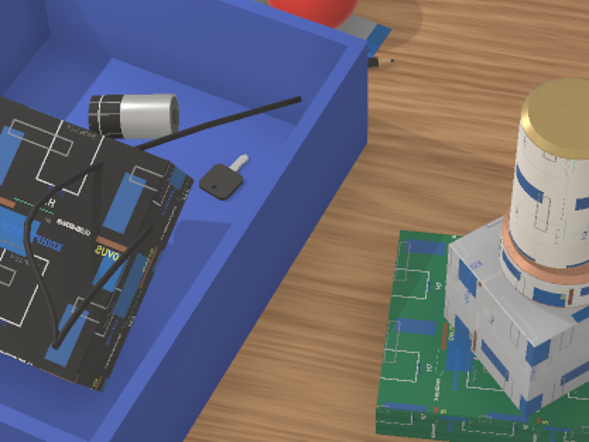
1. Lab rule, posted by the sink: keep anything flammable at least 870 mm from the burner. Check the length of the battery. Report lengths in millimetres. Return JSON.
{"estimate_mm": 66}
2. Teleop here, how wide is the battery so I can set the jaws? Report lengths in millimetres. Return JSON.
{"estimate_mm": 32}
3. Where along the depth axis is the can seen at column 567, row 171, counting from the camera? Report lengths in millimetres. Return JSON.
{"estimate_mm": 1131}
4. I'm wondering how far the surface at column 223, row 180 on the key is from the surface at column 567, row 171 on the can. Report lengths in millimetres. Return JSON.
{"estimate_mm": 400}
